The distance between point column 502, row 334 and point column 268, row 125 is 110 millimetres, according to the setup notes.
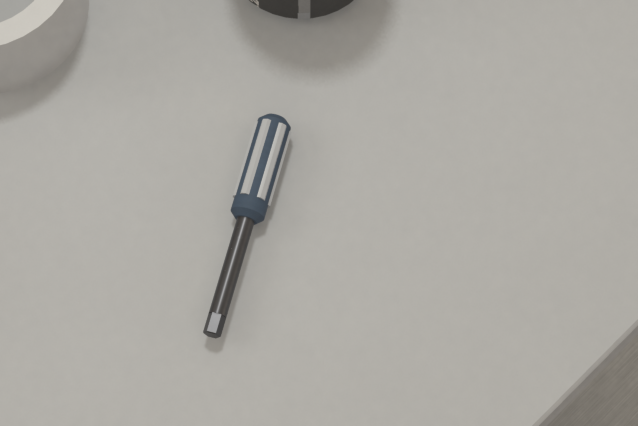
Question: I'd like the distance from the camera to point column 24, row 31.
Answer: 634 millimetres

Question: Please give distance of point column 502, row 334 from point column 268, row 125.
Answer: 110 millimetres

